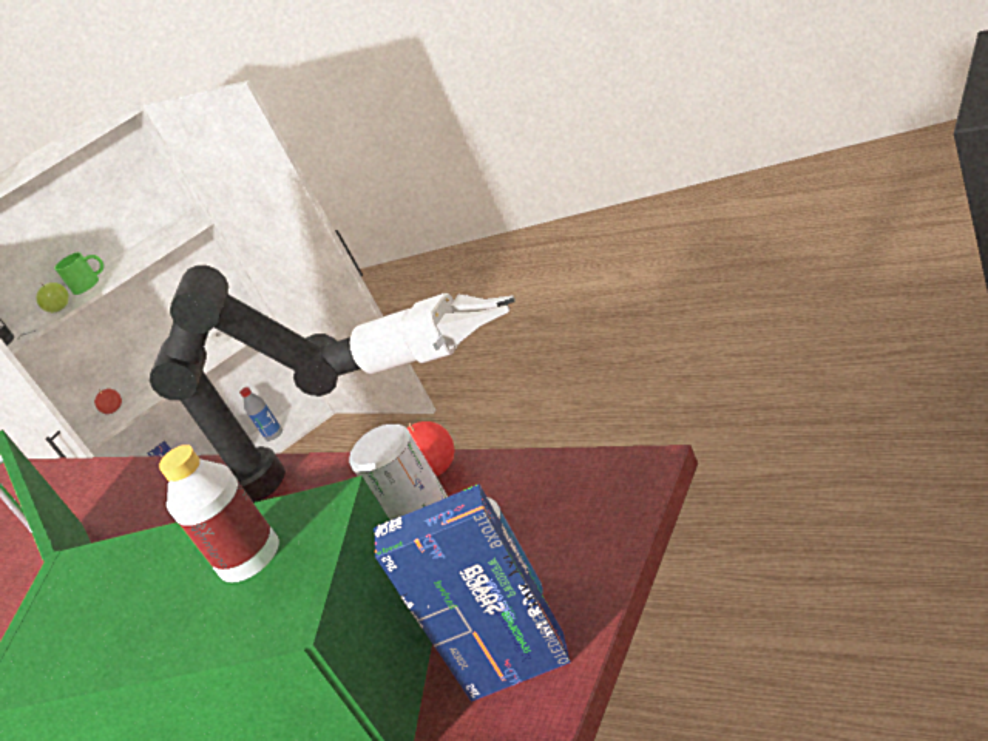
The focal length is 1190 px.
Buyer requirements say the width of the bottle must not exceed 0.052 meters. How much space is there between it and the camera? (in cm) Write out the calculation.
Real size ~ 5.6 cm
Opposite edges: (187, 532), (242, 490)
Size in pixels = sqrt((242 - 187)**2 + (532 - 490)**2) = 69 px
Distance from the camera = focal length * real size / size in pixels = 1190 * 5.6 / 69 = 96.6 cm
